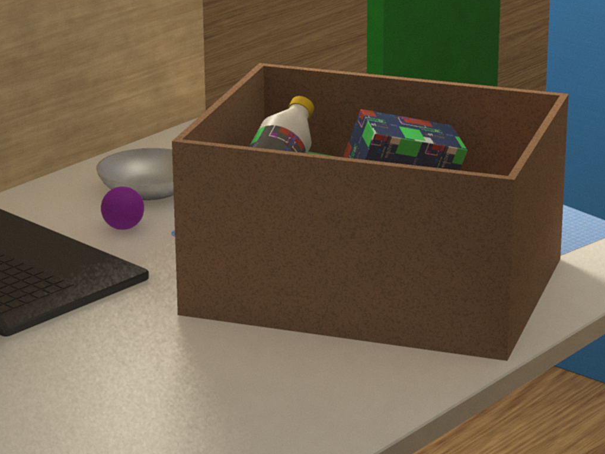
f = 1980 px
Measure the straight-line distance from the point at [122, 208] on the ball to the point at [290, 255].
0.36 m.
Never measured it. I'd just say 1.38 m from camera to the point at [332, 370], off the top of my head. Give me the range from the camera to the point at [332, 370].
2.22 m.
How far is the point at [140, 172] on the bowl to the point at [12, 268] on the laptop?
0.36 m.
